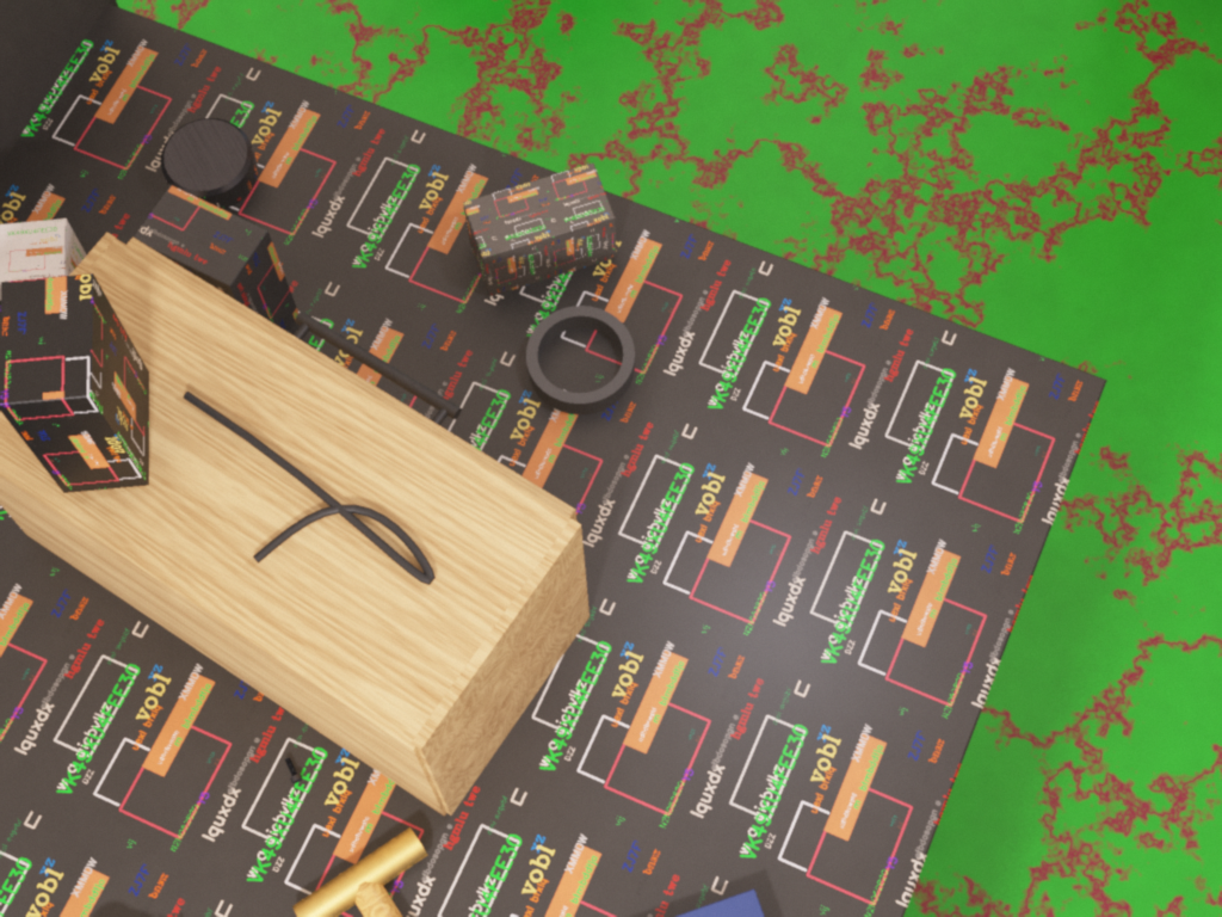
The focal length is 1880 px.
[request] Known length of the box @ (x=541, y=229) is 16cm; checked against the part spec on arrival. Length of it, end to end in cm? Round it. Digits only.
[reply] 16
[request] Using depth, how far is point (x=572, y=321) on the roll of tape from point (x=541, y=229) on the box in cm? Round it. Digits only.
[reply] 11
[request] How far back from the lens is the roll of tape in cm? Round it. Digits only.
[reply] 213
